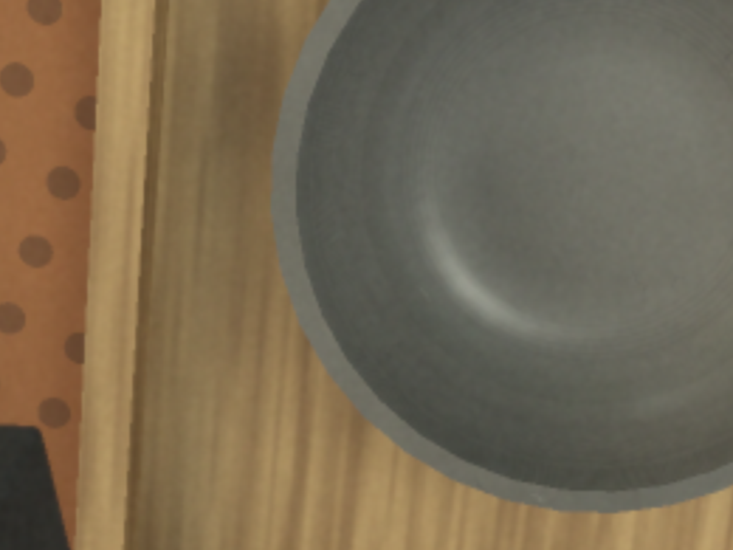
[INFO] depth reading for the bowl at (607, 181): 178 millimetres.
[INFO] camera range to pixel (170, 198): 187 millimetres.
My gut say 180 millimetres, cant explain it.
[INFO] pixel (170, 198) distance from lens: 187 millimetres.
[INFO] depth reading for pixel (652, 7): 170 millimetres.
